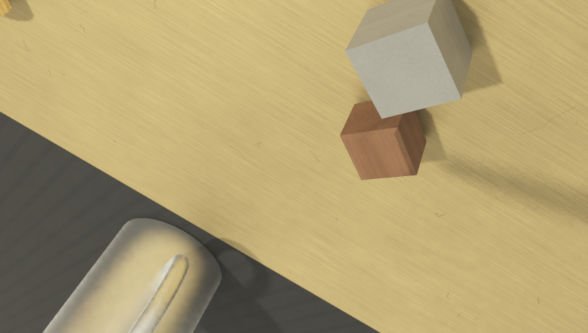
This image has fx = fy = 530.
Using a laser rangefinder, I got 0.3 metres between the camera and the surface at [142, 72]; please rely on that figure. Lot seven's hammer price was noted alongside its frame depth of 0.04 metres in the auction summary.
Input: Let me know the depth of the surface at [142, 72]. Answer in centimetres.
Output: 30 centimetres
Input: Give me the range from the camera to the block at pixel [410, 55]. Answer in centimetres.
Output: 19.4 centimetres
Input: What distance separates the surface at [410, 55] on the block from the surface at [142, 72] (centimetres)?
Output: 16.7 centimetres
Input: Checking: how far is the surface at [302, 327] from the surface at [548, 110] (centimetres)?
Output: 28.4 centimetres
